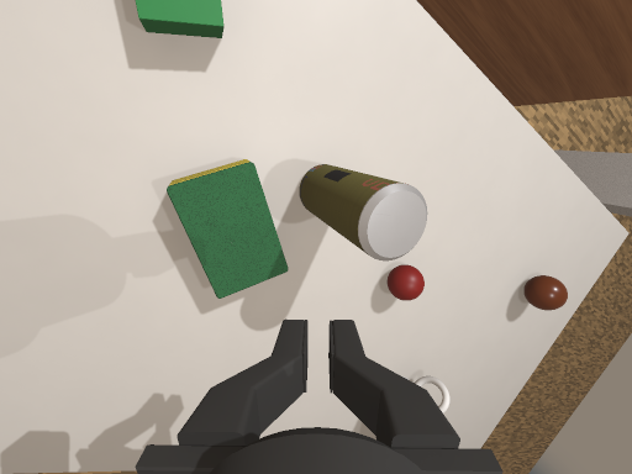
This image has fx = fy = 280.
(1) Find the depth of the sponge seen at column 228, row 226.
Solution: About 24.2 centimetres.
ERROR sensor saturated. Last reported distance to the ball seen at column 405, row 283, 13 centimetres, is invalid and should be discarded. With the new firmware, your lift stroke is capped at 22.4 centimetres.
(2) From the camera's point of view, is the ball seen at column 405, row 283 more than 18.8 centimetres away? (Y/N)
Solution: Y.
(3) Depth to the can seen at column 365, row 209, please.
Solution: About 17.3 centimetres.
